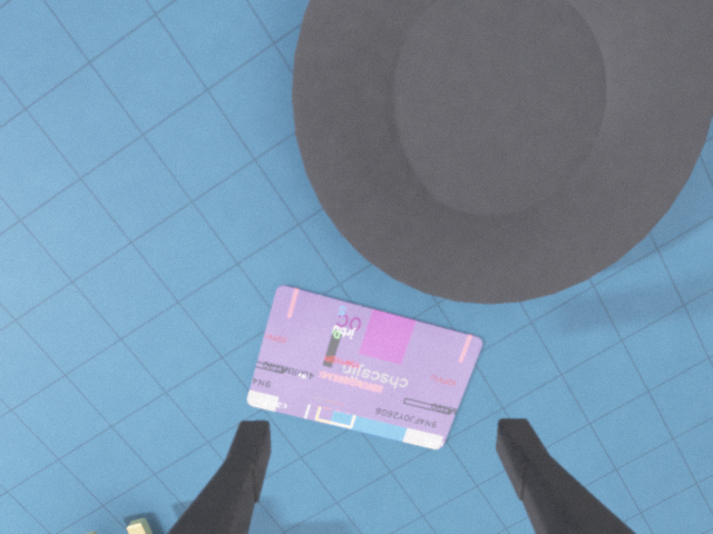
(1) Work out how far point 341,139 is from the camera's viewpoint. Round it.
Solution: Approximately 0.16 m
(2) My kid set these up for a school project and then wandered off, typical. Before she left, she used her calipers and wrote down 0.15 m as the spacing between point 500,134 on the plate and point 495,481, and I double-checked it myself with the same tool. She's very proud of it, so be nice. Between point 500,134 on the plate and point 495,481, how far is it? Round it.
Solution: 0.15 m
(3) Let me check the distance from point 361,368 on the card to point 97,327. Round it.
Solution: Approximately 0.11 m
